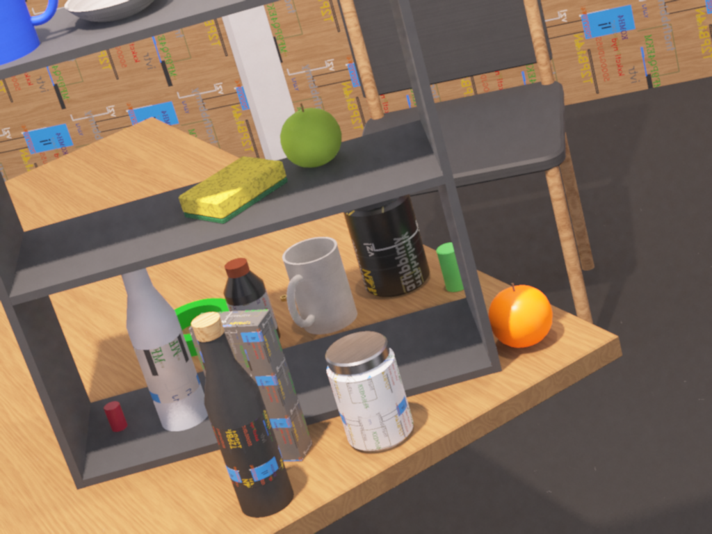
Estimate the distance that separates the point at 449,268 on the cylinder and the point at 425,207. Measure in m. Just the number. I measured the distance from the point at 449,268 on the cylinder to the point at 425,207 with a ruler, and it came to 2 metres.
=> 2
